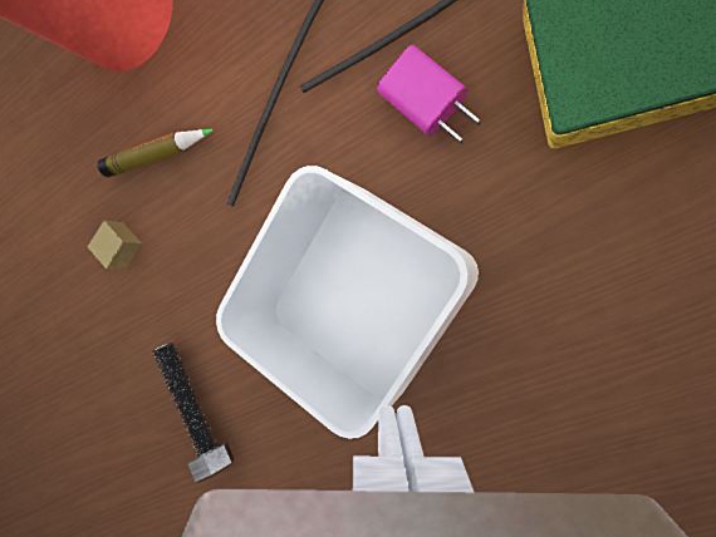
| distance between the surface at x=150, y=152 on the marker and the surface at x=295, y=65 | 118 mm |
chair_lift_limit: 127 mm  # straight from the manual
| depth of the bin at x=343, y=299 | 275 mm |
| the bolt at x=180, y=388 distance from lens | 299 mm |
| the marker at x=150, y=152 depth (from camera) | 311 mm |
